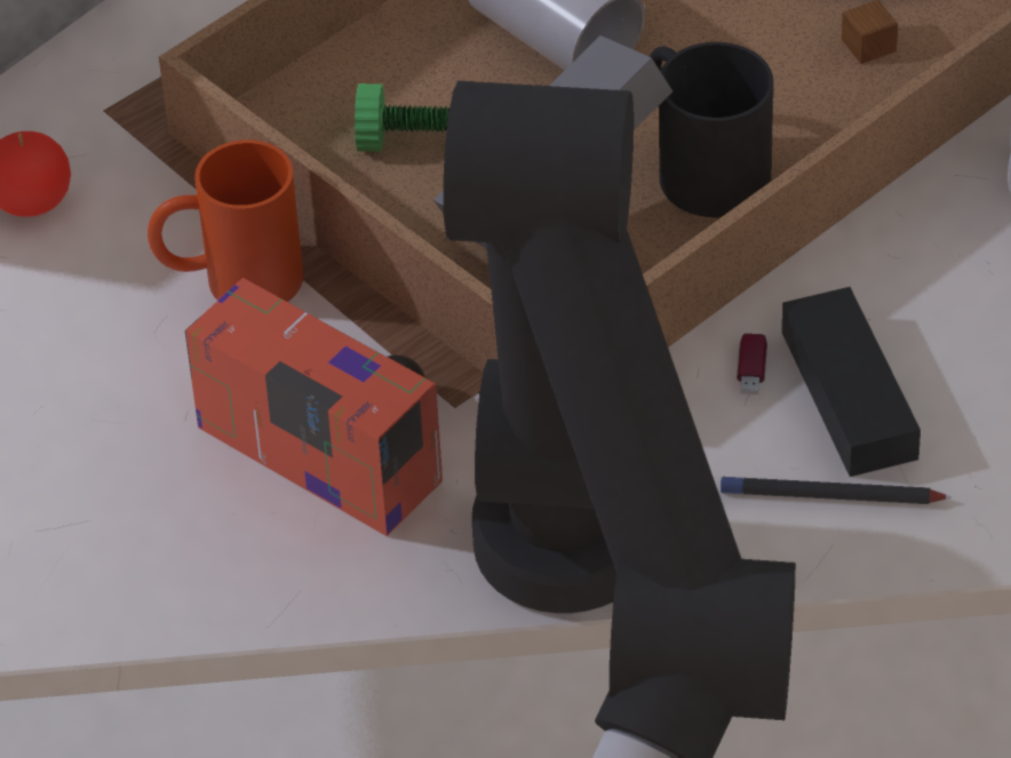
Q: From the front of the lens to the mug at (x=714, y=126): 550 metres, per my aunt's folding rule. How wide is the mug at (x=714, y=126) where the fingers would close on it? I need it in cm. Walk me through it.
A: 550 metres can't be right, so I'll go by the picture.
Distance from the camera ~ 264.6 cm
Opposite edges: (659, 133), (772, 125)
Size in the image = sqrt((772 - 659)**2 + (133 - 125)**2) = 113 px
Focal length ~ 3860 px
Actual size = distance from the camera * size in the image / focal length = 264.6 * 113 / 3860 = 7.7 cm
